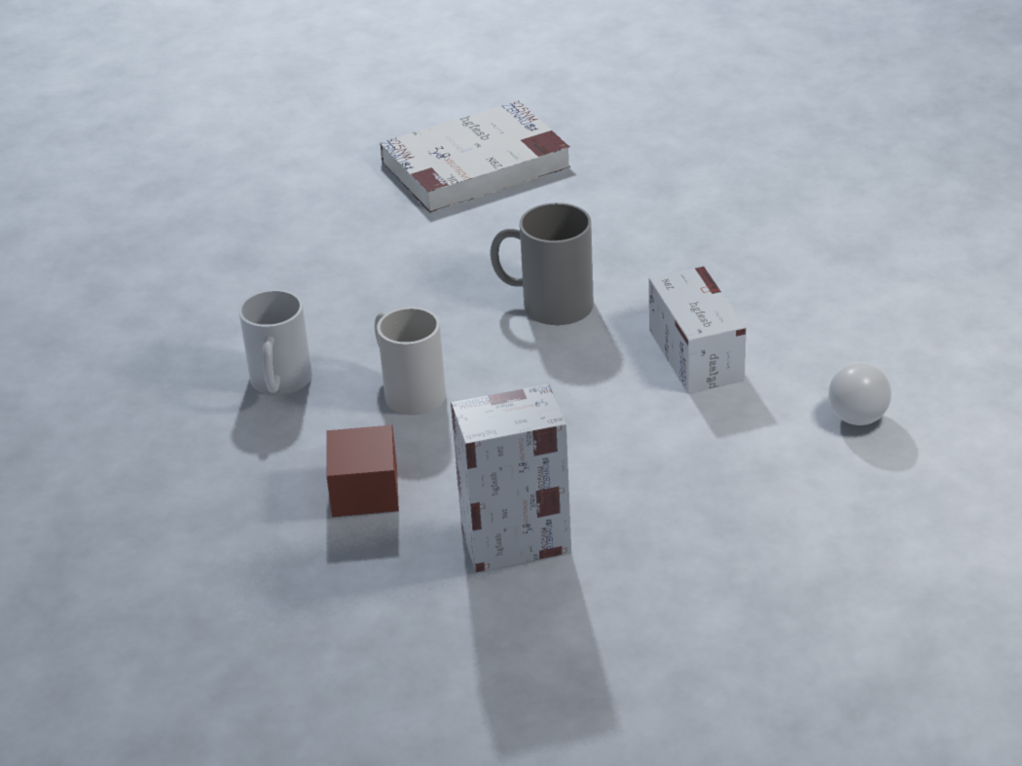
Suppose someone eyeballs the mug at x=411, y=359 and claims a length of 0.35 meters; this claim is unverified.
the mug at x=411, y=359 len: 0.11 meters
